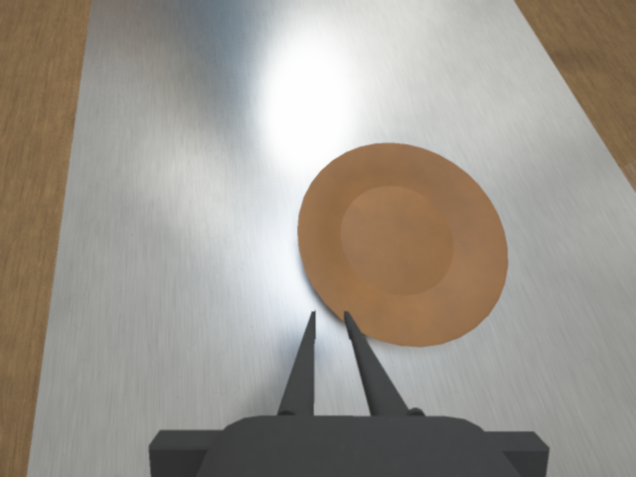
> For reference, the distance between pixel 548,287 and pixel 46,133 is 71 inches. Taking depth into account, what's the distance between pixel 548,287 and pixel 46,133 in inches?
71 inches
